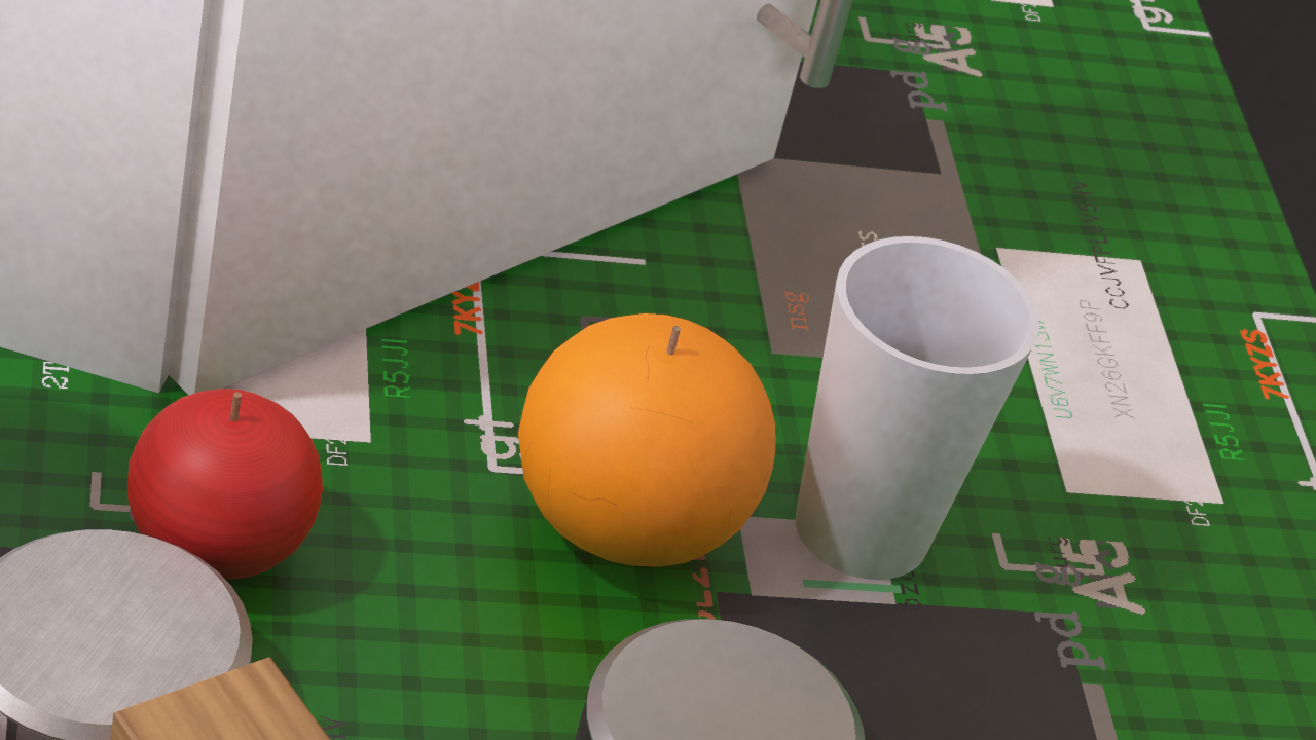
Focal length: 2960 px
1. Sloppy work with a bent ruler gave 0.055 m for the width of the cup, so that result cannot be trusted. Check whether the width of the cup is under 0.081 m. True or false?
True
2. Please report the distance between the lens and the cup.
0.926 m
